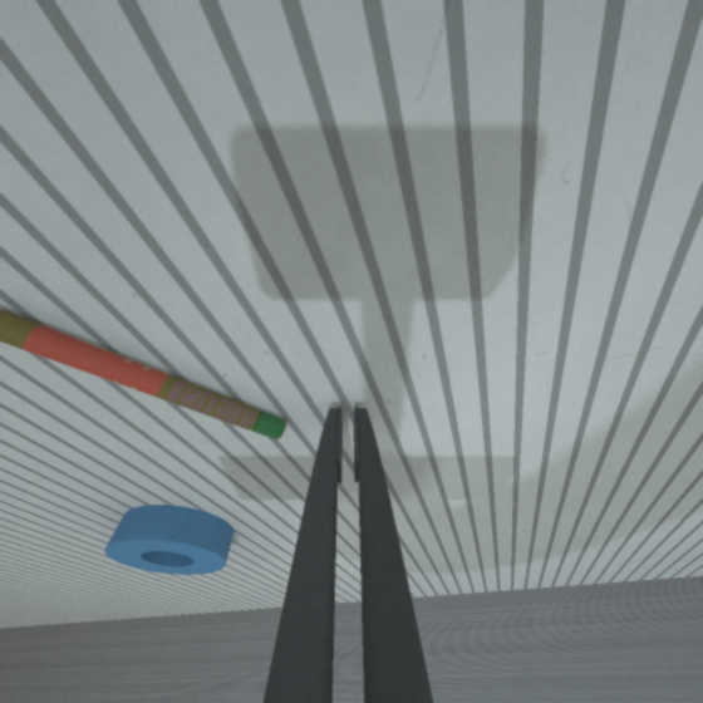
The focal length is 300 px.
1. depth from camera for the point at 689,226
roughly 8 centimetres
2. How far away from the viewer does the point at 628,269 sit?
roughly 8 centimetres
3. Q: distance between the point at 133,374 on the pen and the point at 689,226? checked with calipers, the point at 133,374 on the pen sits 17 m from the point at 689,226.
It looks closer to 17 centimetres, so I'd double-check that 17 m.
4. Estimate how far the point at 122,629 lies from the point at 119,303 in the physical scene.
roughly 75 centimetres
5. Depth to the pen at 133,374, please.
roughly 10 centimetres
